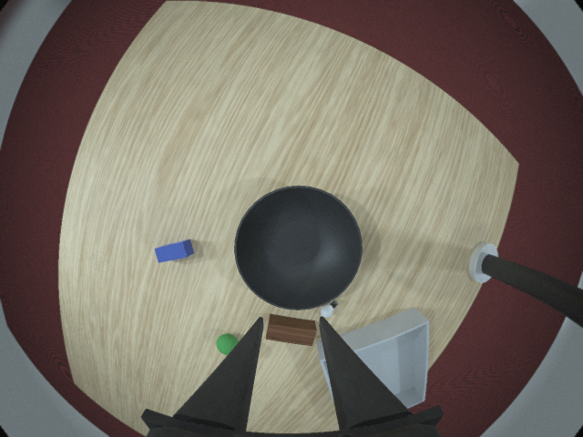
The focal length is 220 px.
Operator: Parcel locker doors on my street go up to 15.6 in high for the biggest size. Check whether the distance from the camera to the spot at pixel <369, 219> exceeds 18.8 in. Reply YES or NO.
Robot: NO
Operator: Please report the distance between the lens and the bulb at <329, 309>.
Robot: 13.9 in
